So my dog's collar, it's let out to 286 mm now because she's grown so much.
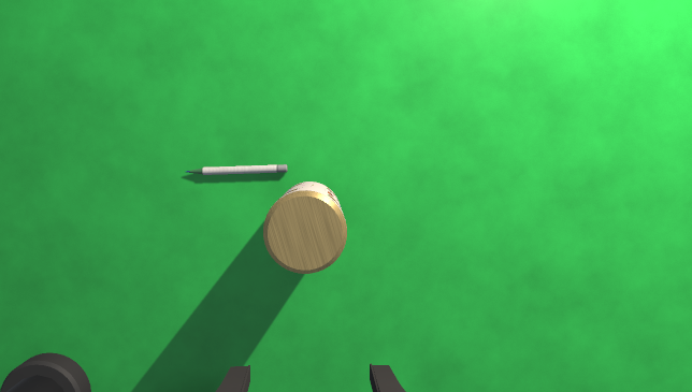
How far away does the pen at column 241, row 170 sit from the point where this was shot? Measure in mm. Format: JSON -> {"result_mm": 413}
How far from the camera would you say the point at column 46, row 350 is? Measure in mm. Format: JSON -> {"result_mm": 427}
